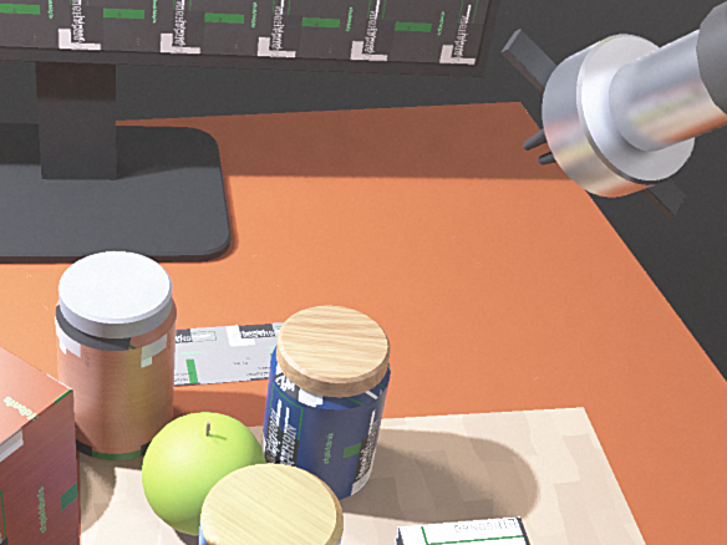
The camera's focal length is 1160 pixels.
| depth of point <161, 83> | 2418 millimeters |
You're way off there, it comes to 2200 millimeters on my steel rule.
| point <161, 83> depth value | 2200 millimeters |
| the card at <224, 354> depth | 719 millimeters |
